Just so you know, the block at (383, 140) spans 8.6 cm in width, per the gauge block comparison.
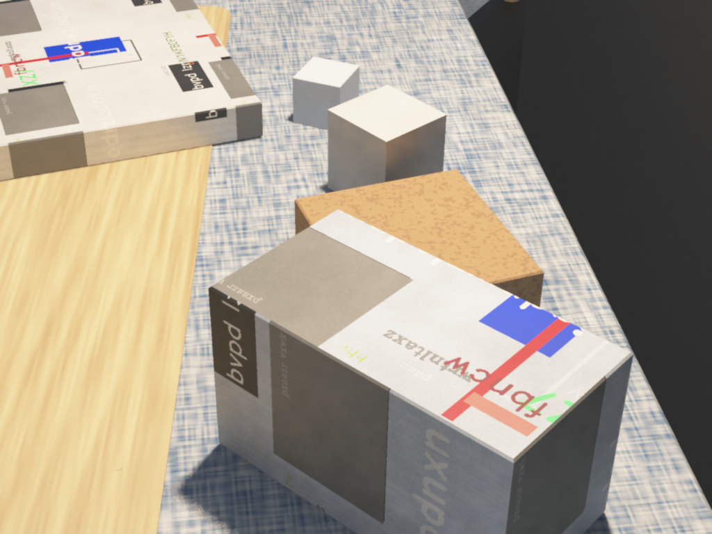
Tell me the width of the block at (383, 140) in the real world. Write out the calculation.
True size = 8.6 cm (given)
No estimate is needed, so the answer is 8.6 cm.
